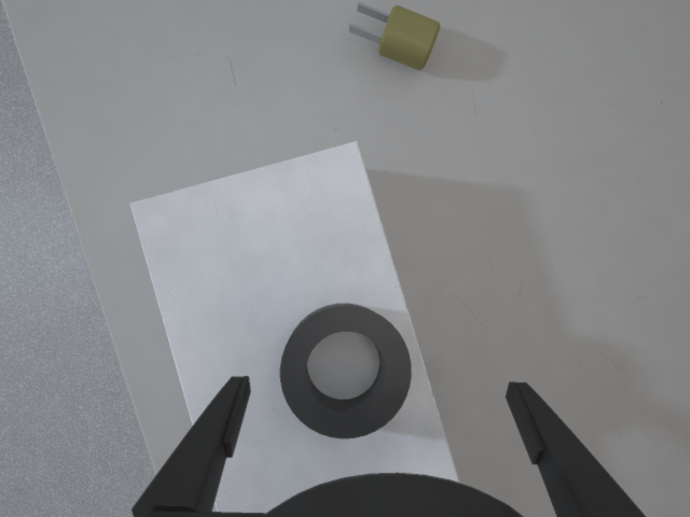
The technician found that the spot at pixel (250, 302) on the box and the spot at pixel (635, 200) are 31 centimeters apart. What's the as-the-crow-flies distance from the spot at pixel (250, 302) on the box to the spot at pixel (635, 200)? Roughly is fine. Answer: 31 centimeters
